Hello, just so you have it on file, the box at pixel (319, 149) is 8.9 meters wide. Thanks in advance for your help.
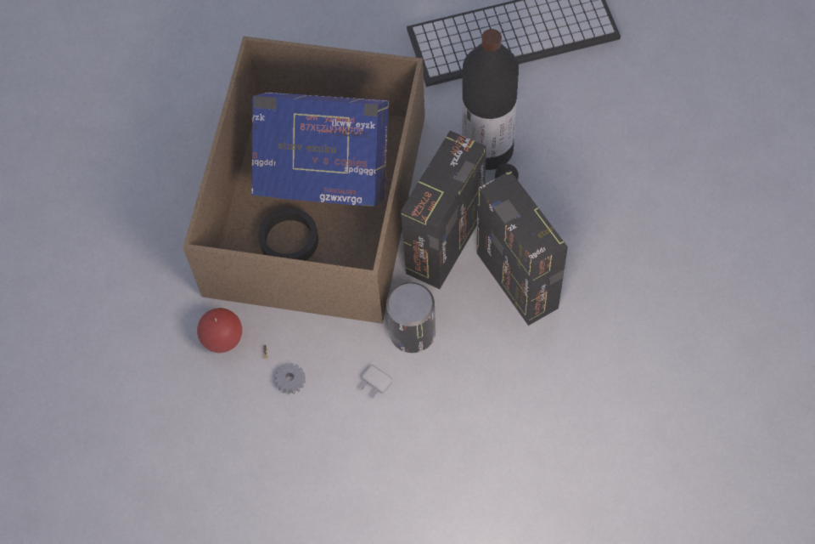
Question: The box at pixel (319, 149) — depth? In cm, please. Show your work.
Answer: 8.9 meters can't be right, so I'll go by the picture.
Real size ≈ 21.3 cm
Endpoints: (252, 144), (385, 153)
Apparent size = √((385 - 252)² + (153 - 144)²) = 133 px
Focal length ≈ 1360 px
Distance from the camera = focal length · real size / apparent size = 1360 · 21.3 / 133 = 217.8 cm
